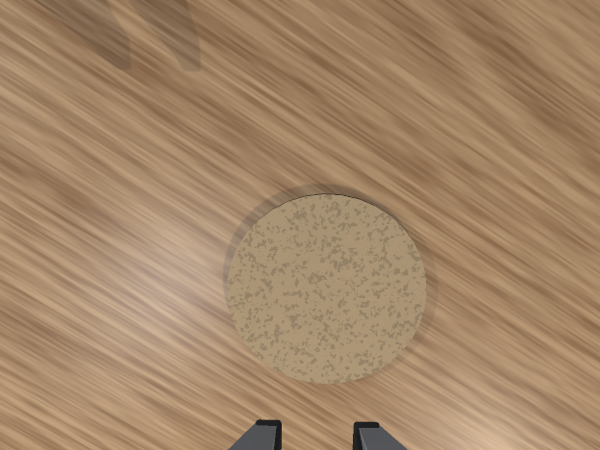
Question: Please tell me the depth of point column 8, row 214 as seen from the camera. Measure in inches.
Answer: 8.2 inches

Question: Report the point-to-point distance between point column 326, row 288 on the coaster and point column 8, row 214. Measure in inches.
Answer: 6.5 inches

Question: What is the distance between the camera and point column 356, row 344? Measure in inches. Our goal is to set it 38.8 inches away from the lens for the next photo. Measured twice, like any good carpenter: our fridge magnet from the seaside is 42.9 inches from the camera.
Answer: 8.3 inches

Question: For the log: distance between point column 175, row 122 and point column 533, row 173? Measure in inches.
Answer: 6.8 inches

